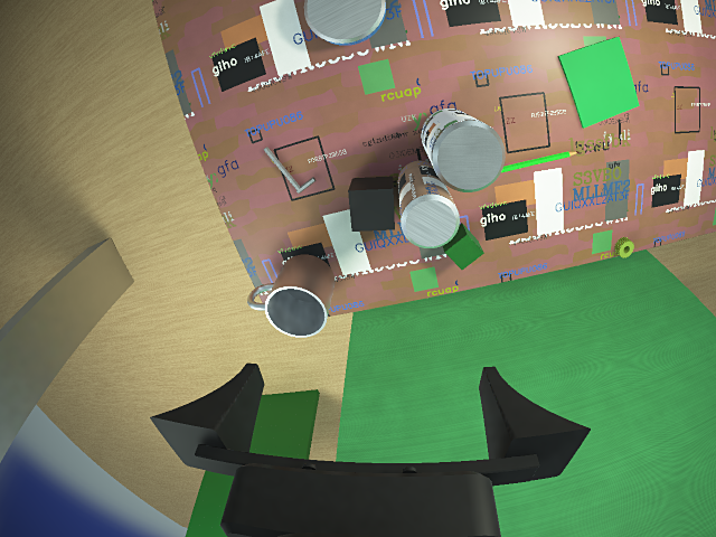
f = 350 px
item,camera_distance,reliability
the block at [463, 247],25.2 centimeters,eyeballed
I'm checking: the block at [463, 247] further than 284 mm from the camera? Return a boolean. True
